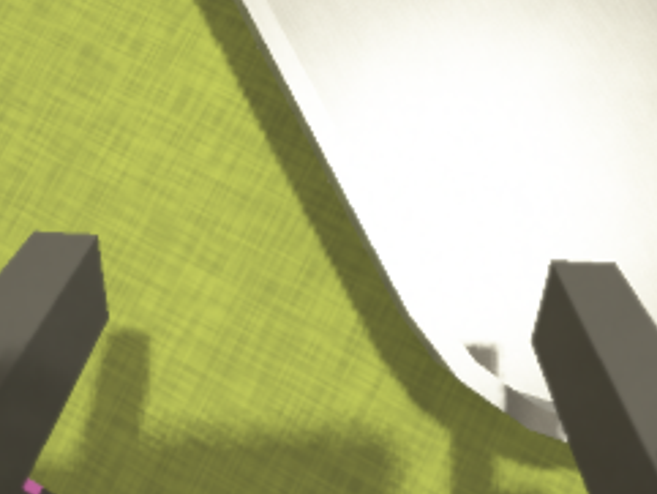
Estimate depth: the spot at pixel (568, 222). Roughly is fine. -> 19 centimetres.
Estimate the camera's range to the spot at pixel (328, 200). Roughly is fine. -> I'd estimate 20 centimetres.
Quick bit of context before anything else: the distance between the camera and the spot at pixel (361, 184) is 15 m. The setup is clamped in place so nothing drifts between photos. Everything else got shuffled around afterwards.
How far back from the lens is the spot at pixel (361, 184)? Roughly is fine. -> It looks closer to 15 centimetres, so I'd double-check that 15 m.
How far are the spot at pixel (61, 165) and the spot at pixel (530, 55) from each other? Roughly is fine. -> I get 15 centimetres.
